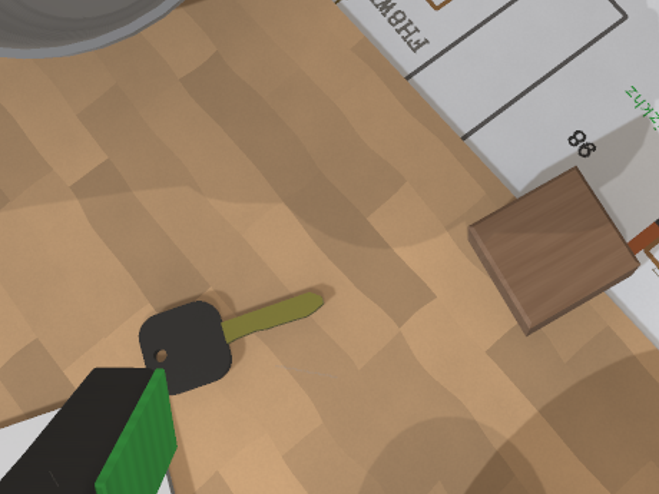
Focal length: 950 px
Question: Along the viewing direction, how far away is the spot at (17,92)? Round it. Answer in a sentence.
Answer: The scene depth at the spot at (17,92) is 32 cm.

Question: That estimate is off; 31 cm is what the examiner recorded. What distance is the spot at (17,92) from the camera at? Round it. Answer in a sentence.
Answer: The camera is separated from the spot at (17,92) by 31 cm.

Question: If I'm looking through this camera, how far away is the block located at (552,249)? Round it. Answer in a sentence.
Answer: The block located at (552,249) has a depth from the camera of 26 cm.

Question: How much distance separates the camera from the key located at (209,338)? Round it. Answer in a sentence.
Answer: The depth of the key located at (209,338) is 28 cm.

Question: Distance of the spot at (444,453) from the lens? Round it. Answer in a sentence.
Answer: Seen from the camera, the spot at (444,453) lies at a depth of 27 cm.

